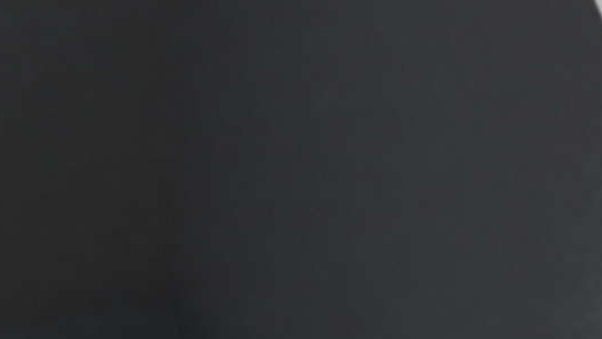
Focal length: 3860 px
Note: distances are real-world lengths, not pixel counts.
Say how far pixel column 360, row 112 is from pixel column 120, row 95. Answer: about 137 millimeters
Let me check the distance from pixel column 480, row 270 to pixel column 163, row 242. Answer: about 211 millimeters
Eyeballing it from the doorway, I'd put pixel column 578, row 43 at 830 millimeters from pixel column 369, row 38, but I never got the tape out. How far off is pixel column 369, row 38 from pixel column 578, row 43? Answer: about 93 millimeters
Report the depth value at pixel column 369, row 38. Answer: about 465 millimeters
